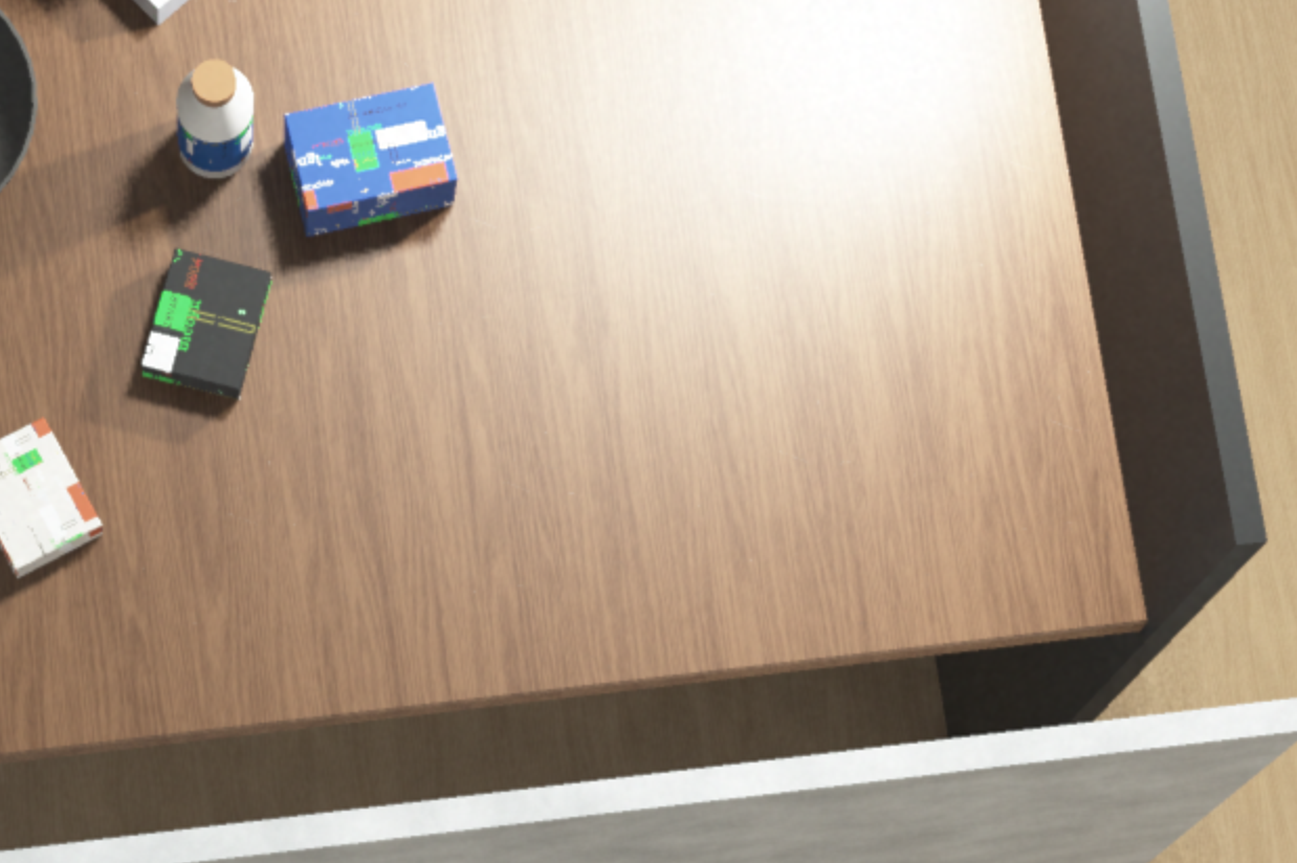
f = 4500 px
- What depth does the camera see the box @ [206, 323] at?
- 3.08 m.
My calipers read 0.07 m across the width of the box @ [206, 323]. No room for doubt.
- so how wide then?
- 0.07 m.
